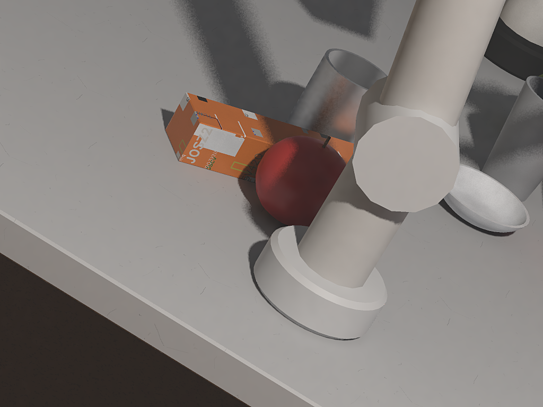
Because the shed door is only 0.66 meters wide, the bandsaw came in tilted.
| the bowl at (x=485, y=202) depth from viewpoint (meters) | 1.8 |
